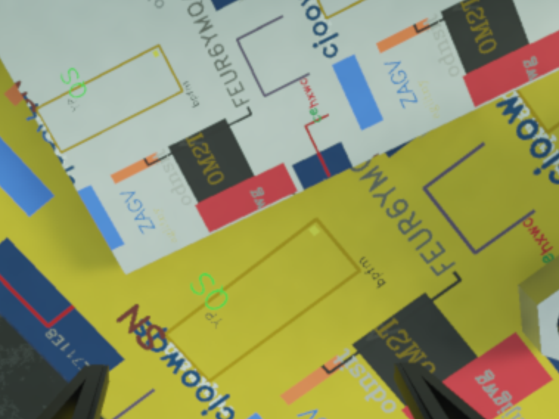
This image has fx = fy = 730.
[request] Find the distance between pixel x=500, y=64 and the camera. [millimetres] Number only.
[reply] 282
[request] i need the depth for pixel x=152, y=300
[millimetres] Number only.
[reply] 312
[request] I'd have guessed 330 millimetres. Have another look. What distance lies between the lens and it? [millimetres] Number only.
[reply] 312
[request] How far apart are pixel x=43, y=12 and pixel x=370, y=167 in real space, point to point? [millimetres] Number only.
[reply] 141
